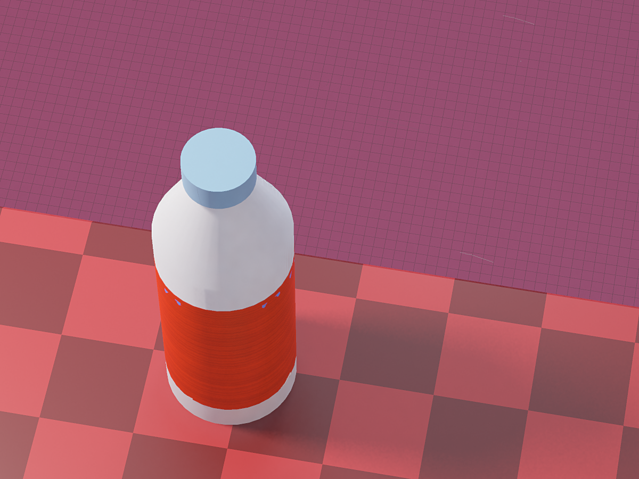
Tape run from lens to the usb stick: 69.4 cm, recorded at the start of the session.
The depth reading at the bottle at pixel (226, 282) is 106.2 cm.
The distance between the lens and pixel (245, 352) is 111.1 cm.
